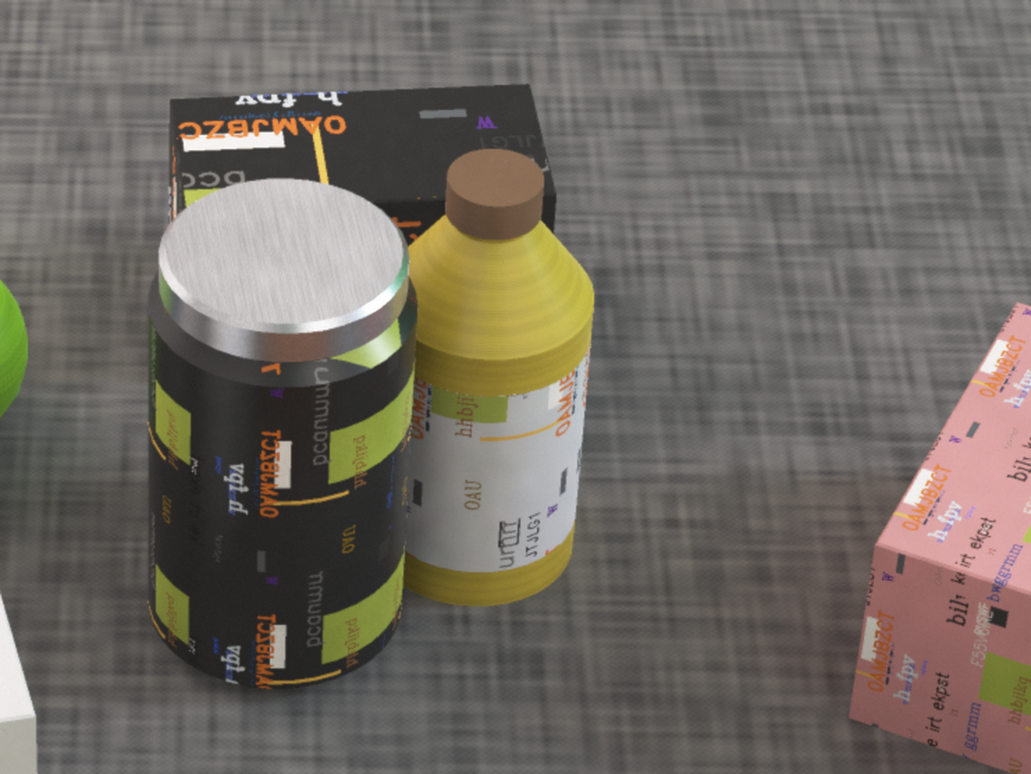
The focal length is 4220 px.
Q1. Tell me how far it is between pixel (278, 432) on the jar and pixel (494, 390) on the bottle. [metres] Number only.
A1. 0.08

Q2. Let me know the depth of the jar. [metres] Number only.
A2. 1.27

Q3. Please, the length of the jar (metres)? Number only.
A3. 0.16

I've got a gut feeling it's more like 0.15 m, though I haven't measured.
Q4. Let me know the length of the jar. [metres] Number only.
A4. 0.16

